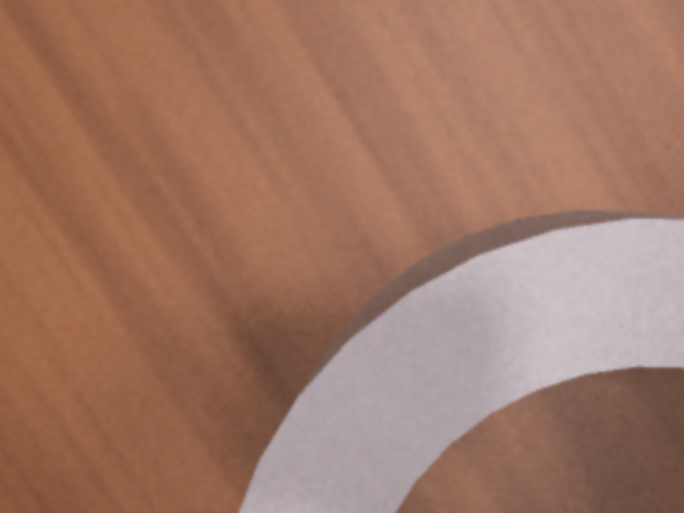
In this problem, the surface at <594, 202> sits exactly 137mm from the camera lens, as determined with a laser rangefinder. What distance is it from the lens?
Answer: 137mm.
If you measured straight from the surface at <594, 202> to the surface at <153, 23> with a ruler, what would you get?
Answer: 66mm.
